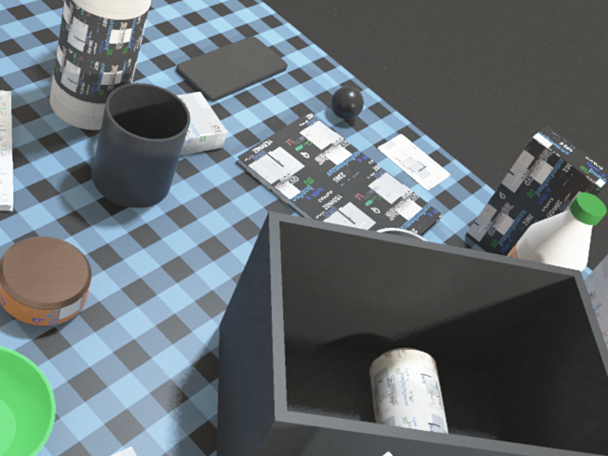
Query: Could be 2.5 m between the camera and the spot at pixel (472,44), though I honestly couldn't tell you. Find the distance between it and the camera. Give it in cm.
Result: 327.1 cm
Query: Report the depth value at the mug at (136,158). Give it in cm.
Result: 87.1 cm
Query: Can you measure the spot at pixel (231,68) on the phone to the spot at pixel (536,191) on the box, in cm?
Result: 41.5 cm
